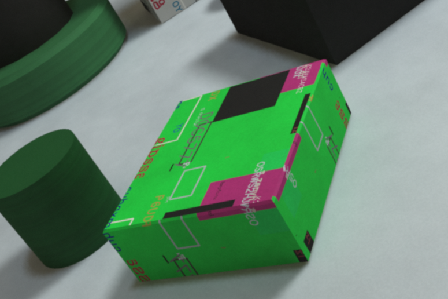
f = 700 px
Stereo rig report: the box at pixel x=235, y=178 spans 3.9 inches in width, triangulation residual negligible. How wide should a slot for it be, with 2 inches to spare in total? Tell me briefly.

It works out to 5.9 inches.

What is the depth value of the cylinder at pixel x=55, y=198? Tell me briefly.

The cylinder at pixel x=55, y=198 has a depth from the camera of 12.6 inches.

